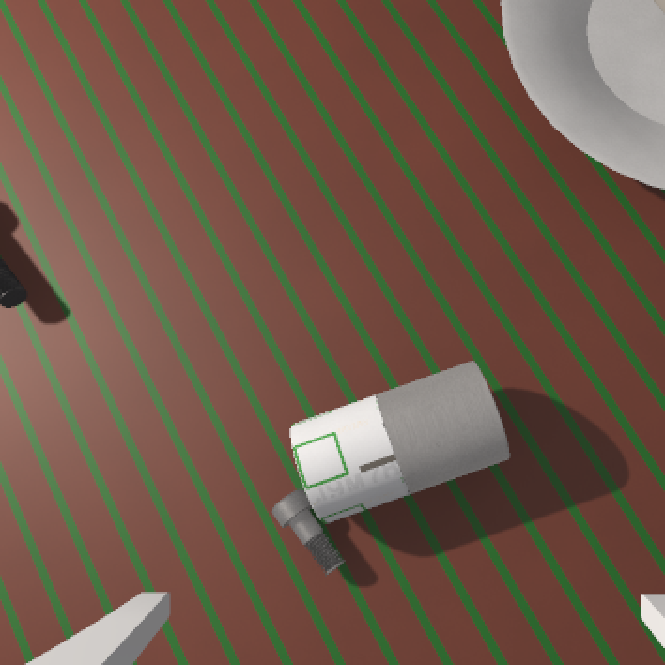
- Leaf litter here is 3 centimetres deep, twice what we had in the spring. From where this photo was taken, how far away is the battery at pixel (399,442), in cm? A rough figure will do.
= 18
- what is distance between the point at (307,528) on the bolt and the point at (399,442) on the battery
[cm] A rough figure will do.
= 5
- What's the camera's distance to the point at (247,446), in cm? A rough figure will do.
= 22
